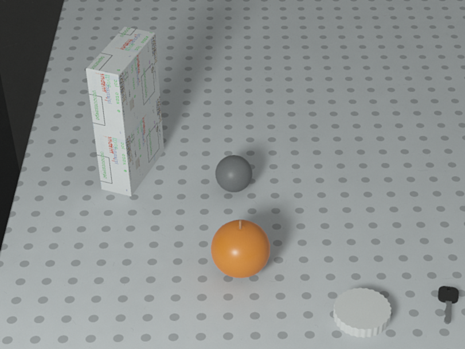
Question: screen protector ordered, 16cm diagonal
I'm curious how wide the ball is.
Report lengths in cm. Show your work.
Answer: Depth: about 112.4 cm
Endpoints: (215, 173), (251, 173)
Size in the image = 251 - 215 = 36 px
Focal length: about 990 px
True size = depth * size in the image / focal length = 112.4 * 36 / 990 = 4.1 cm
